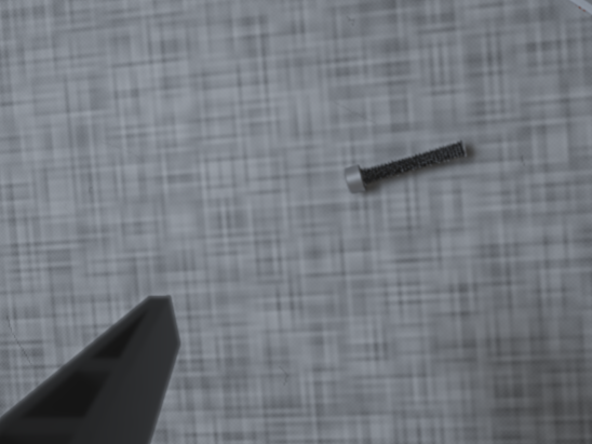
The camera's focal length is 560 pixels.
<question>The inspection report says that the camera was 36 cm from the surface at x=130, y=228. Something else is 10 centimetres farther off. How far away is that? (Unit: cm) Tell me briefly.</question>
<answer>That would be 46 centimetres.</answer>
